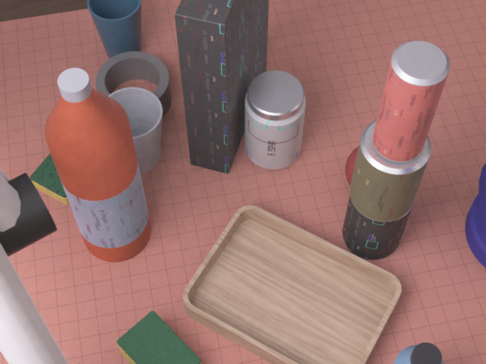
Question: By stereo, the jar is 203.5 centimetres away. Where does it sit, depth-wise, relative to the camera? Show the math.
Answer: Distance: about 203.5 cm (from the question)
So the depth is 203.5 cm.
